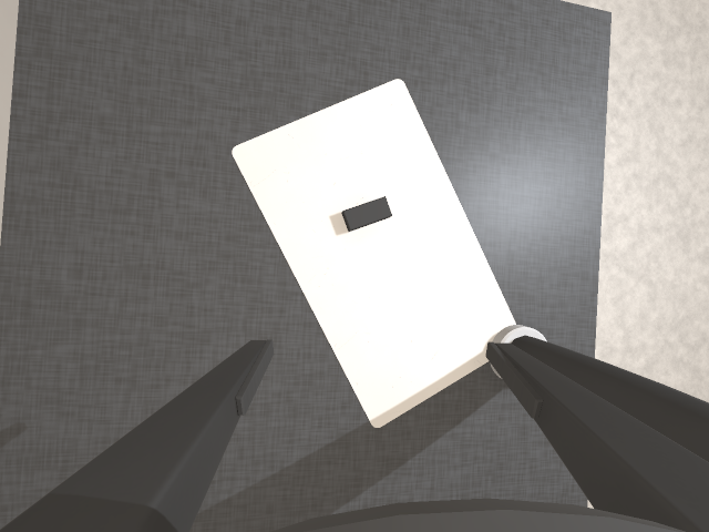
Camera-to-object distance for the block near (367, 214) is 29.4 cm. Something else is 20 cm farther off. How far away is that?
49.4 cm
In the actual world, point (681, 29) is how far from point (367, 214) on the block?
About 186.6 cm
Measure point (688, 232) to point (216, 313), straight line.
About 178.8 cm
